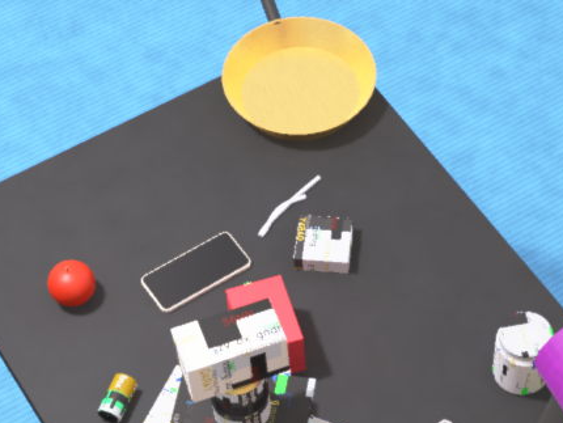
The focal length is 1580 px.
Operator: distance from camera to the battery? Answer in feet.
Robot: Maybe 7.1 feet.
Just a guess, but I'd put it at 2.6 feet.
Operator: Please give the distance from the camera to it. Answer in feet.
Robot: Looks like 7.1 feet.
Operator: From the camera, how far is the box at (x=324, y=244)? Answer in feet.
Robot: Approximately 7.6 feet.
